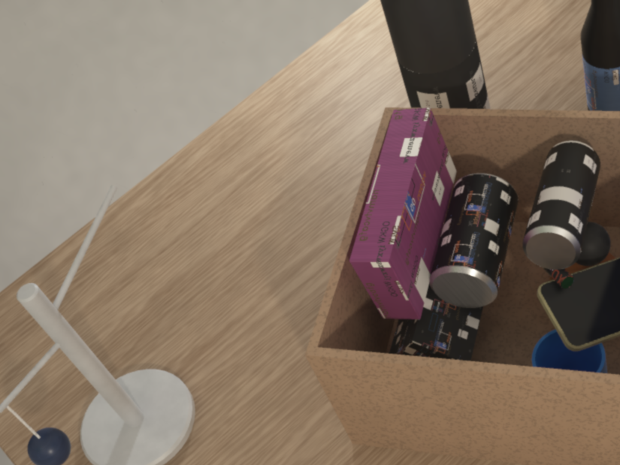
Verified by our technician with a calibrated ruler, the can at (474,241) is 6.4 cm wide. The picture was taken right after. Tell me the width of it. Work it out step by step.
True size = 6.4 cm (from the question)
No estimate is needed, so the answer is 6.4 cm.
